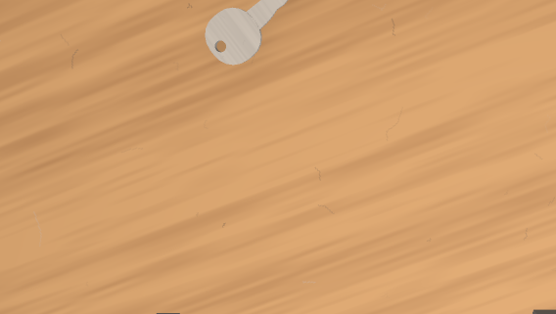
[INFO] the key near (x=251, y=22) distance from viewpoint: 8.4 in
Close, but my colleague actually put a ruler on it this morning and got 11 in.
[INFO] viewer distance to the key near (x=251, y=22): 11 in
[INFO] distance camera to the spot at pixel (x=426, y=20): 10.9 in
